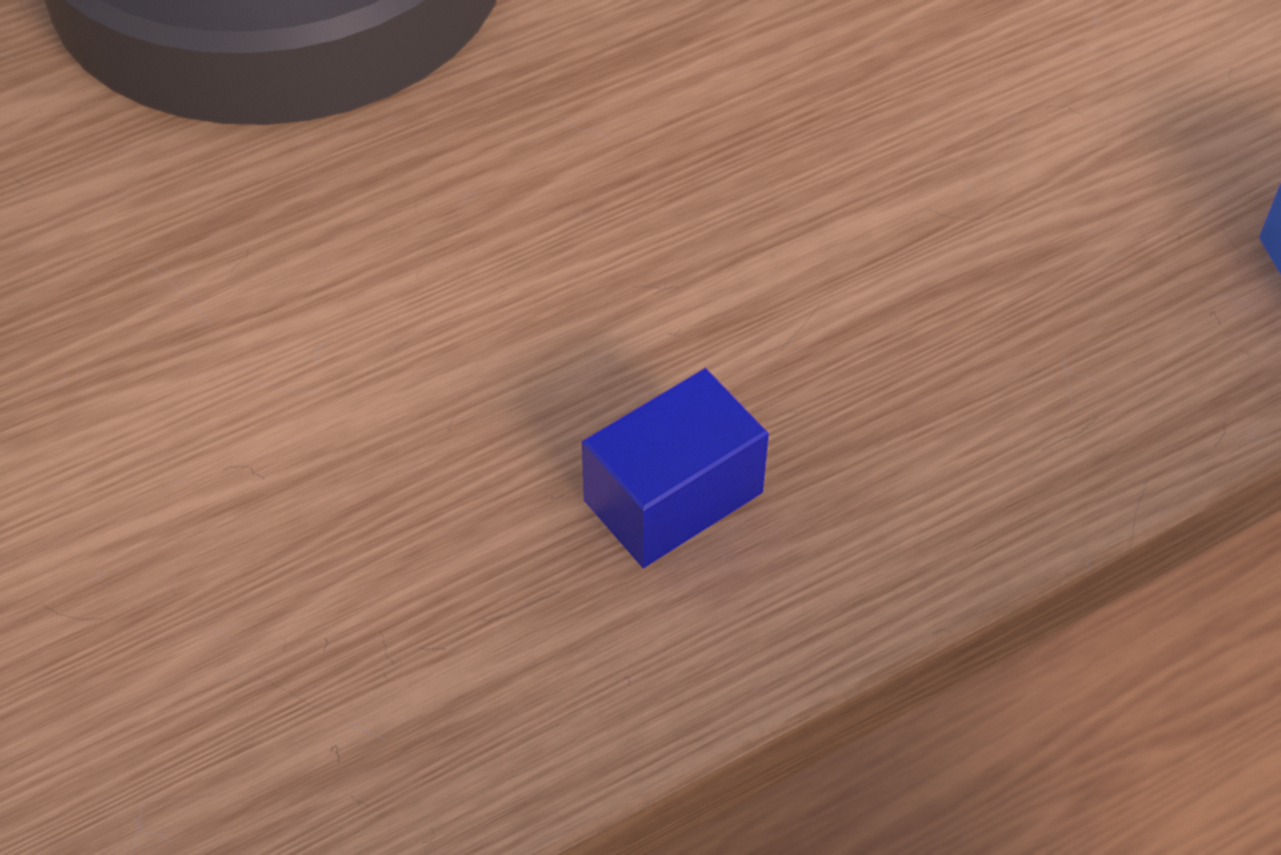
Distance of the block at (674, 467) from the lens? 437 mm
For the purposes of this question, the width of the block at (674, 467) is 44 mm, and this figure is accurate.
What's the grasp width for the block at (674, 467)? 44 mm
